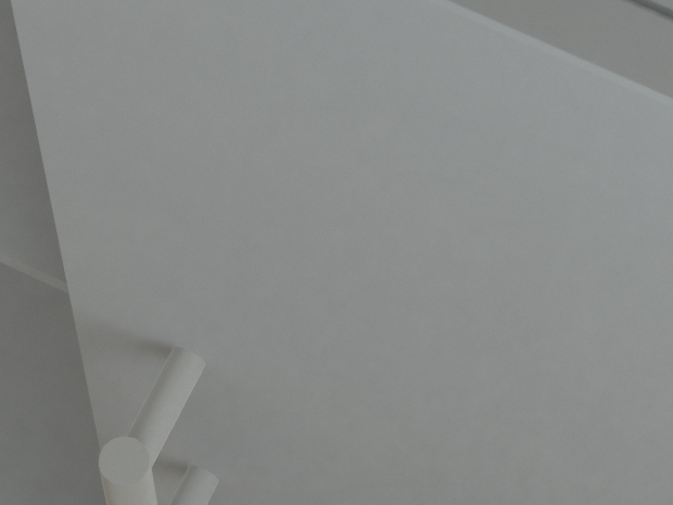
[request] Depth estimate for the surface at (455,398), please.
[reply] Roughly 81.8 centimeters.
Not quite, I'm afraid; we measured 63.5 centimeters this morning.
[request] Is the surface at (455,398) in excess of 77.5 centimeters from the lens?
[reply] No
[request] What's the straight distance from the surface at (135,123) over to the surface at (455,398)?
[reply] Straight line: 7.8 centimeters.
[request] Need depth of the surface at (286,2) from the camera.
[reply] Depth: 52.3 centimeters.
